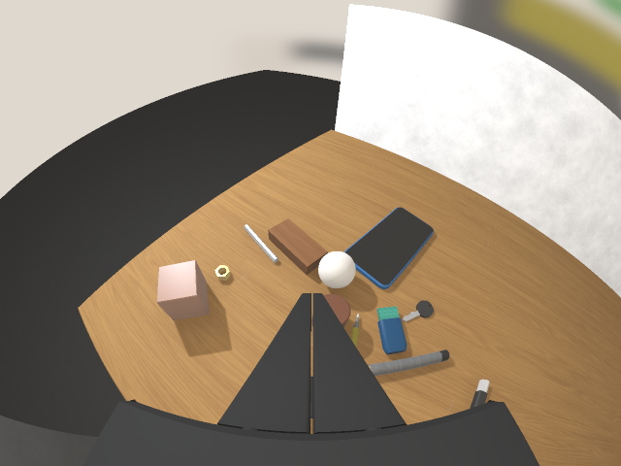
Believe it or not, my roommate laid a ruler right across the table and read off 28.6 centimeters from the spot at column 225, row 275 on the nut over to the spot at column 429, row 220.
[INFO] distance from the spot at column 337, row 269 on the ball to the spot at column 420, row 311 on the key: 10.3 centimeters
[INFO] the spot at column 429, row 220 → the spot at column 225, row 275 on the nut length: 28.6 centimeters
